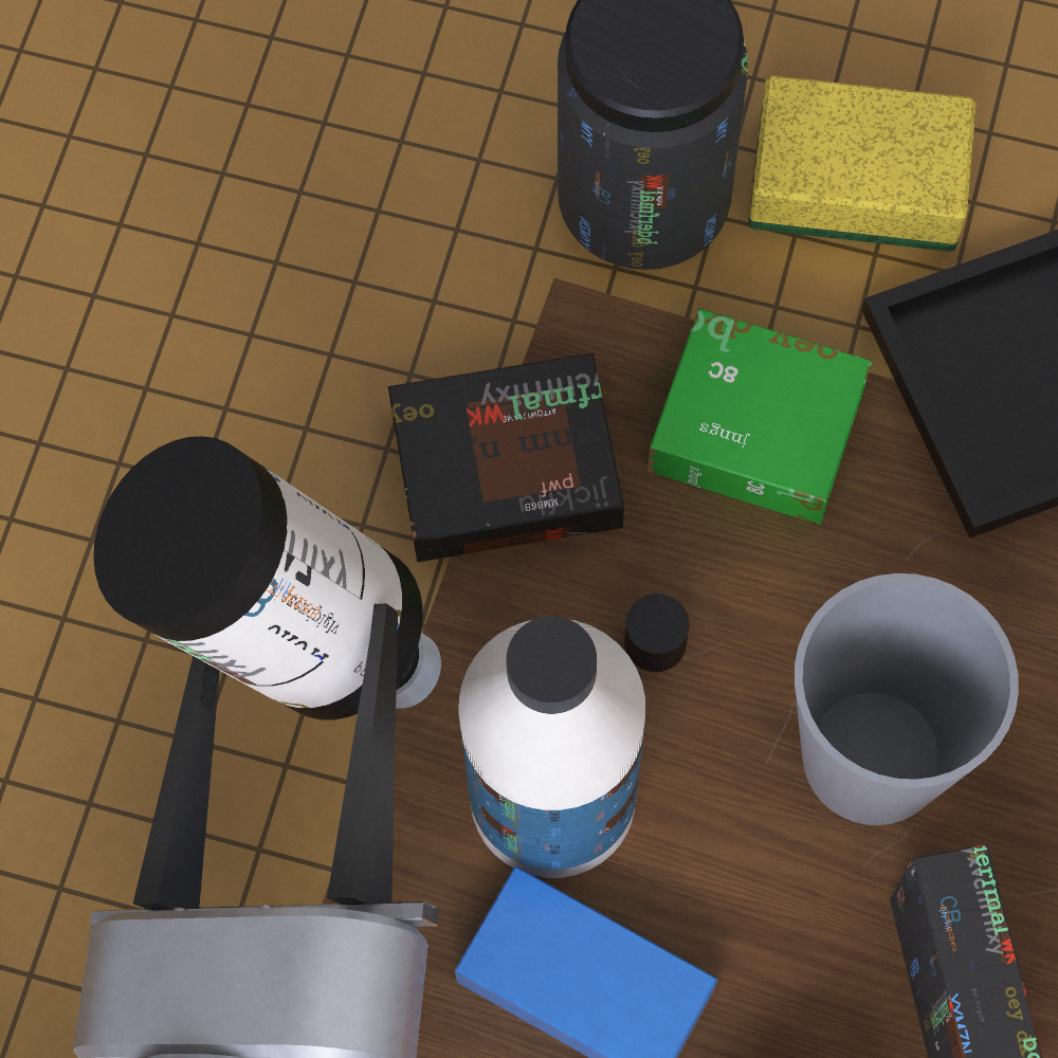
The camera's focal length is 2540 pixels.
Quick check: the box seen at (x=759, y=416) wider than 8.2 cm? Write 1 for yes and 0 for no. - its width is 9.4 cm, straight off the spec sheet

1

